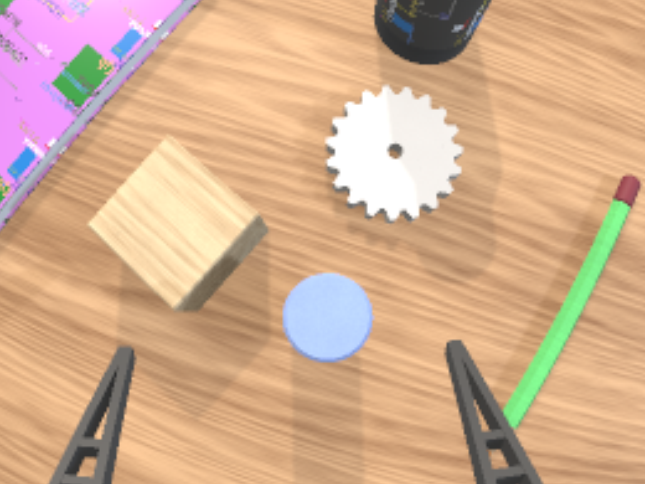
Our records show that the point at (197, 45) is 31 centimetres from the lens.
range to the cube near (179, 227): 24 centimetres
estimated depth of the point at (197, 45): 31 centimetres
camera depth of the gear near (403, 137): 29 centimetres
